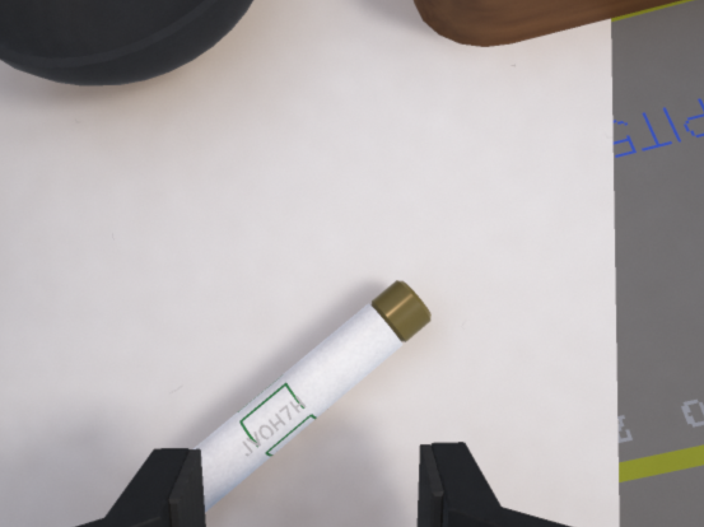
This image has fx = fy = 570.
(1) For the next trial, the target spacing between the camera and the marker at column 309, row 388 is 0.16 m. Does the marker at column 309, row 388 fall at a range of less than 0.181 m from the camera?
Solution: yes
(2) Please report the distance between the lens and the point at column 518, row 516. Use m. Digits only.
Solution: 0.089
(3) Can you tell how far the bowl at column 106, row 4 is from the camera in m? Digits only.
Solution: 0.189
